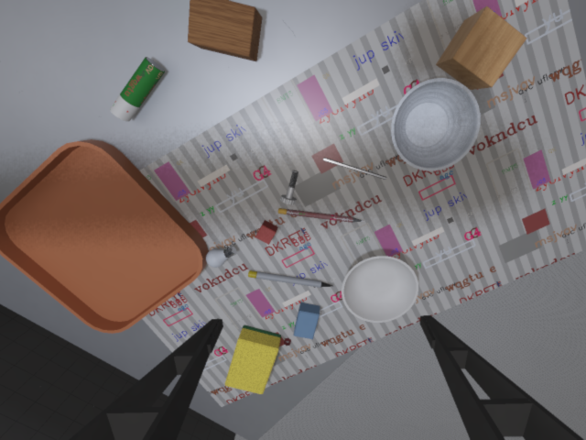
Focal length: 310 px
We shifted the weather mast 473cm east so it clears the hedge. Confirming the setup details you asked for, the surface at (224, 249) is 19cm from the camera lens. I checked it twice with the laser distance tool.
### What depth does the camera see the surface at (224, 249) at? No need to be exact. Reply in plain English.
No need to estimate: it's 19cm.

